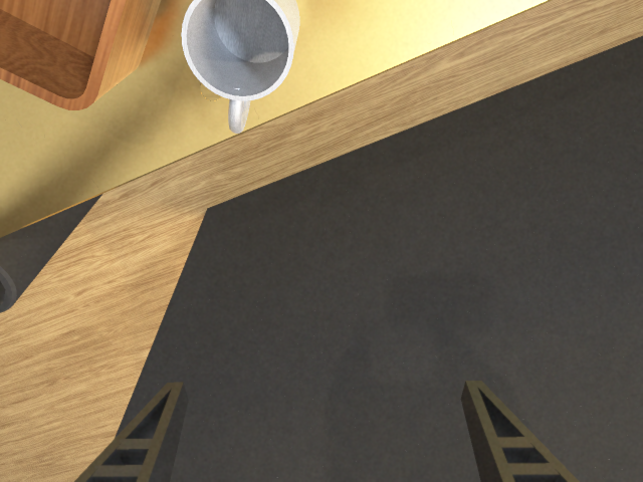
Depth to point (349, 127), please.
1.04 m

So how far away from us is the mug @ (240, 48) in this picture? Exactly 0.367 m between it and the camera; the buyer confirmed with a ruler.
0.367 m

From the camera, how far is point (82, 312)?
1.36 m

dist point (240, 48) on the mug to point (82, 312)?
1.232 m

